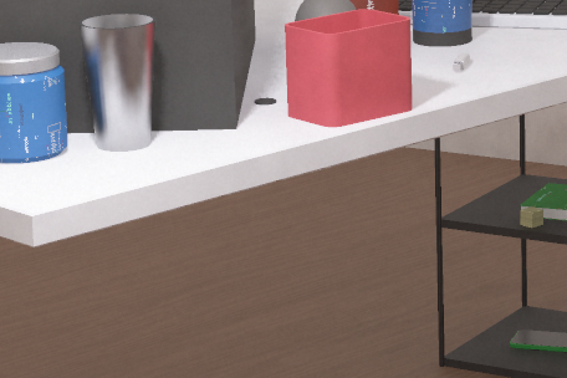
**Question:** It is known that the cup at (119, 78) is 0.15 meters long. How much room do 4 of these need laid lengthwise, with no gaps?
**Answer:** 0.6 meters

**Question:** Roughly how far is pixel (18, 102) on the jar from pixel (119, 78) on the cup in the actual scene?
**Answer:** 0.11 meters

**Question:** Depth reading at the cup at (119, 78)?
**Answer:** 2.59 meters

